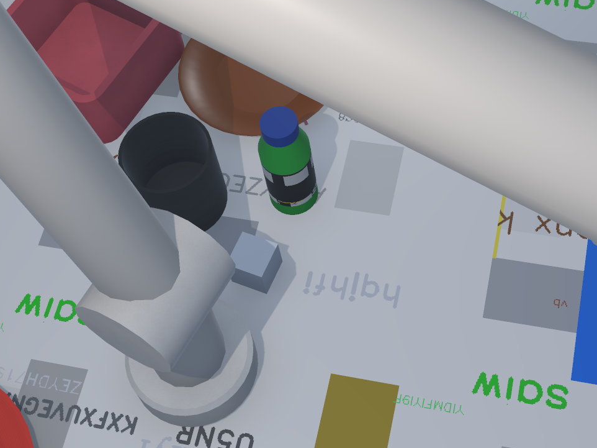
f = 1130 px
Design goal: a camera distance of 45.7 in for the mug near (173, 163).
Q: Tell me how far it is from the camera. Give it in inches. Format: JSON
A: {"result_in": 39.3}
